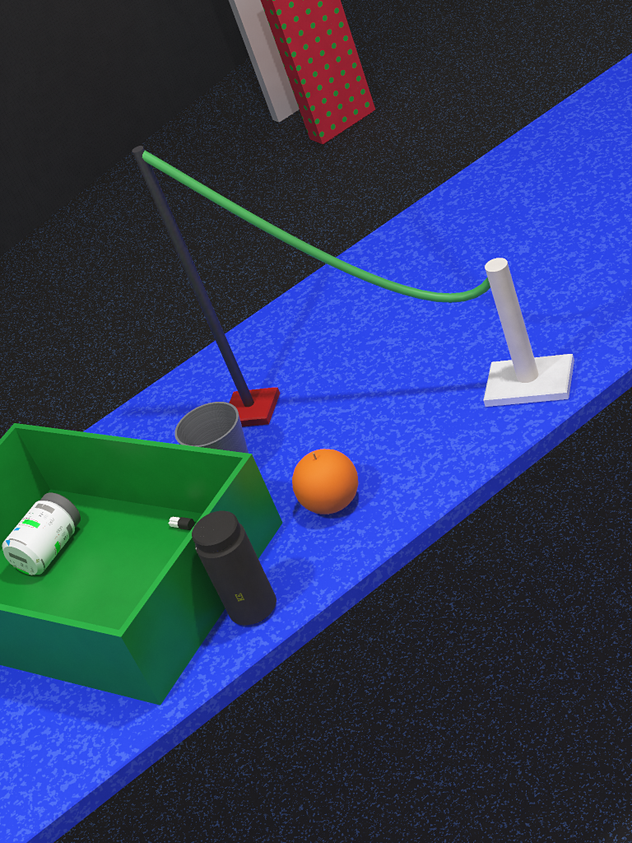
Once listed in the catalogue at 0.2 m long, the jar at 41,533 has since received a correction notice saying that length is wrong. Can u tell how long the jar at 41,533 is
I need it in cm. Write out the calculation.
Distance ≈ 197.5 cm
Endpoints: (15, 566), (68, 501)
Size in the image = sqrt((68 - 15)^2 + (566 - 501)^2) = 84 px
Focal length ≈ 1500 px
Physical size = distance * size in the image / focal length = 197.5 * 84 / 1500 = 11.1 cm
